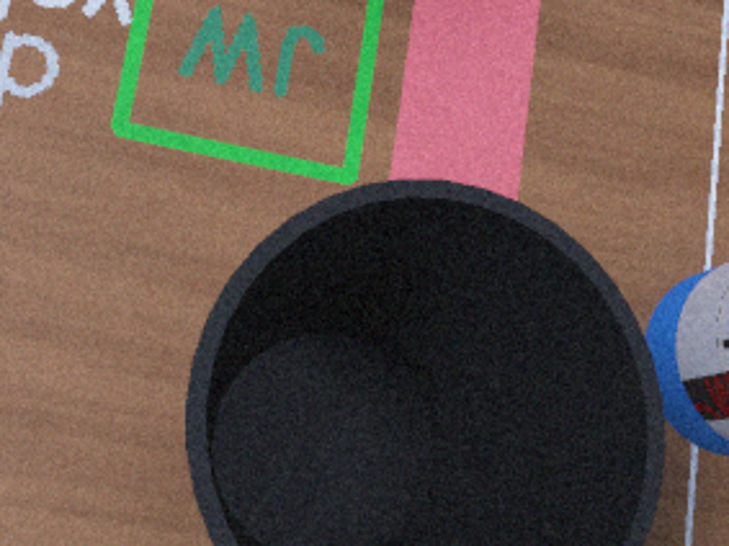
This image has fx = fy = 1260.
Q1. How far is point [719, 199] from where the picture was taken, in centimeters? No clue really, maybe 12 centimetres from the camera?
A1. around 29.8 centimetres

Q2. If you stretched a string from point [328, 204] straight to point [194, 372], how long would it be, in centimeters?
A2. around 3.2 centimetres

